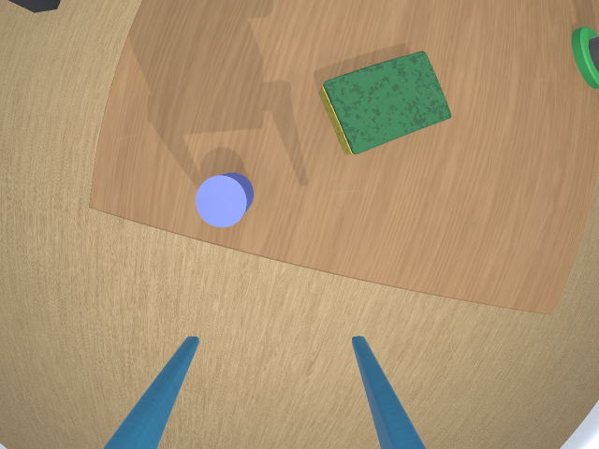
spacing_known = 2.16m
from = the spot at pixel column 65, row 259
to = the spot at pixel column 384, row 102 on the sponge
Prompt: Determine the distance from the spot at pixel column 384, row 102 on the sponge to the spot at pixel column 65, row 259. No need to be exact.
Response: The straight-line distance between the spot at pixel column 384, row 102 on the sponge and the spot at pixel column 65, row 259 is 2.16m.

